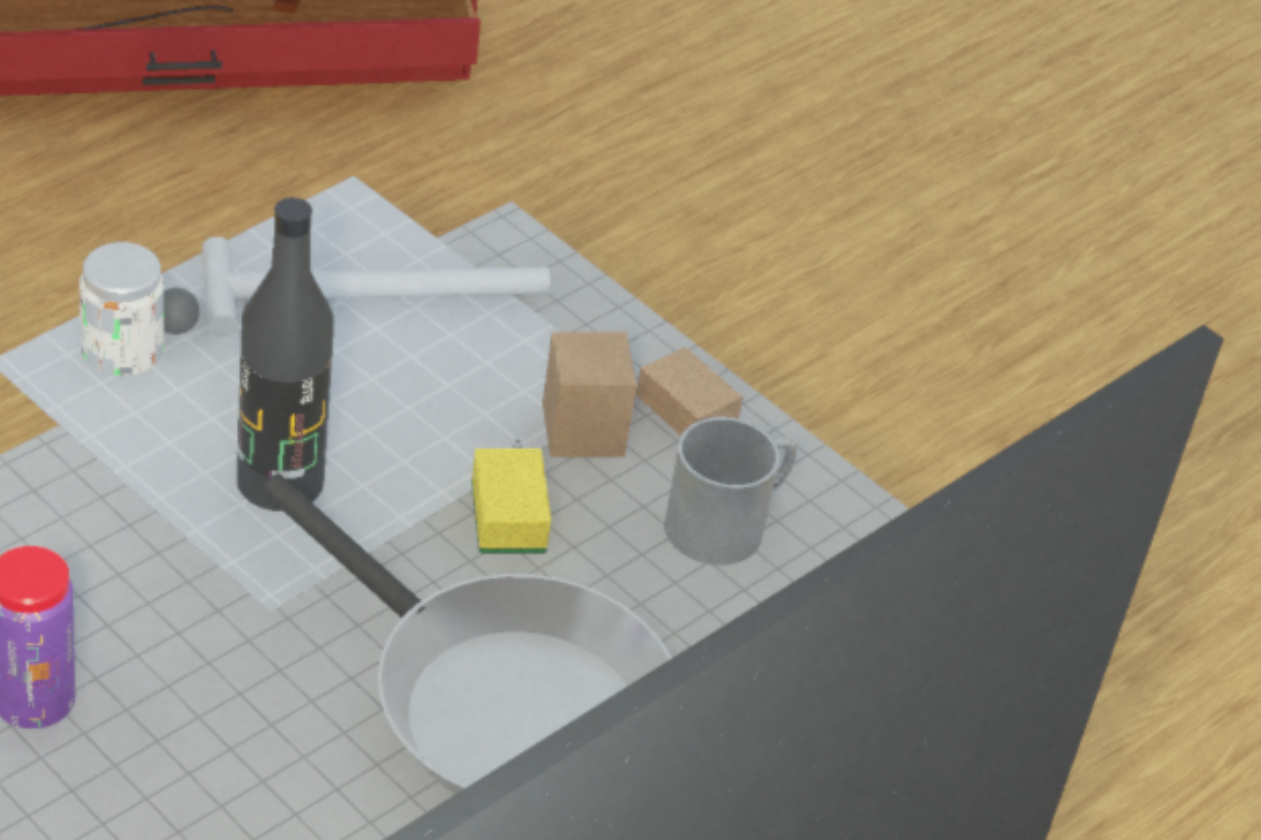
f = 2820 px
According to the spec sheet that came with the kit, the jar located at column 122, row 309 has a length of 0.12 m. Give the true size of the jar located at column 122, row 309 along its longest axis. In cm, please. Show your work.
True size ≈ 12.0 cm (as stated)
So the length is 12.0 cm.
